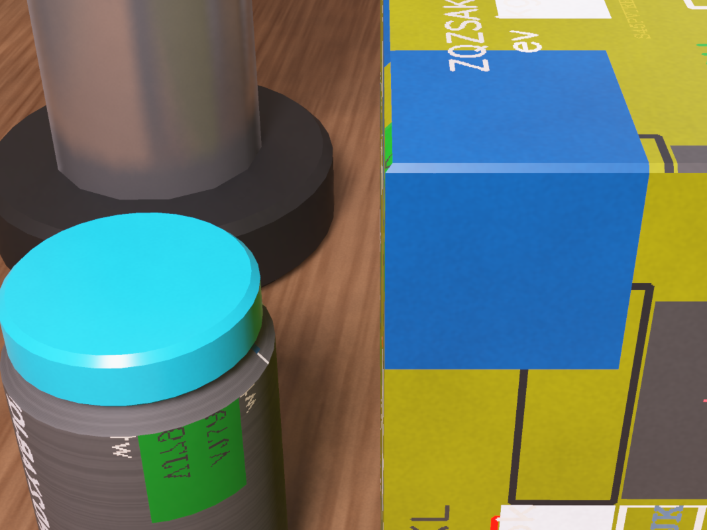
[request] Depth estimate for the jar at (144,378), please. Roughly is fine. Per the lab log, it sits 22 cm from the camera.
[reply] 22 cm
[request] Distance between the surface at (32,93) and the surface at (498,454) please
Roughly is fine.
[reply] 43 cm
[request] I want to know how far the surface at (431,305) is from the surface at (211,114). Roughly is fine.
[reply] 27 cm
